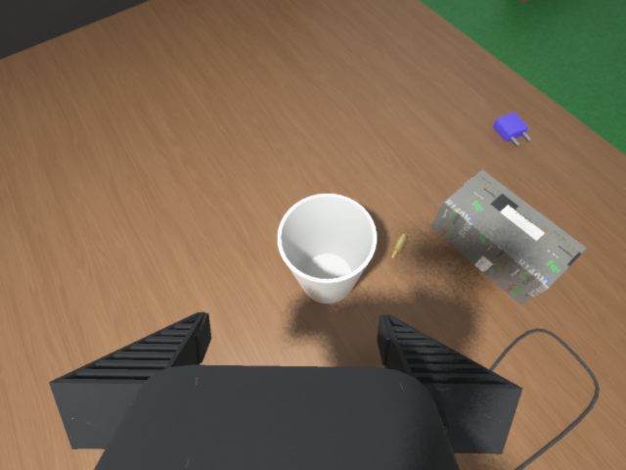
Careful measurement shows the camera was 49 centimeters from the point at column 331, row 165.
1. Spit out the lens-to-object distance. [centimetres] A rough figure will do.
49 centimeters.
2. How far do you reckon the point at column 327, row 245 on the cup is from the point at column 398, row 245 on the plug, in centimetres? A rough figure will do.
8 centimeters.
